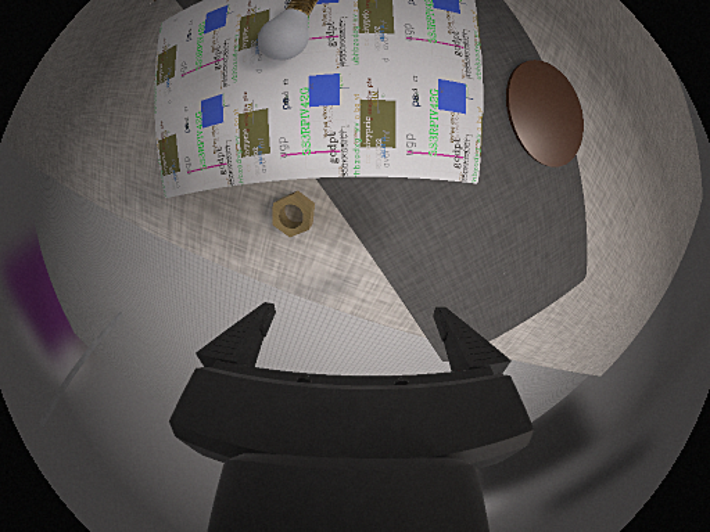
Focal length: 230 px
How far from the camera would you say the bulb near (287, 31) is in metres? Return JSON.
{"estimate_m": 0.066}
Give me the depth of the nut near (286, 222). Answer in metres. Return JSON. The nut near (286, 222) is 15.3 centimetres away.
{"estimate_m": 0.153}
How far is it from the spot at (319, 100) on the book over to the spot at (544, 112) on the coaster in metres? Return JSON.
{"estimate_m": 0.16}
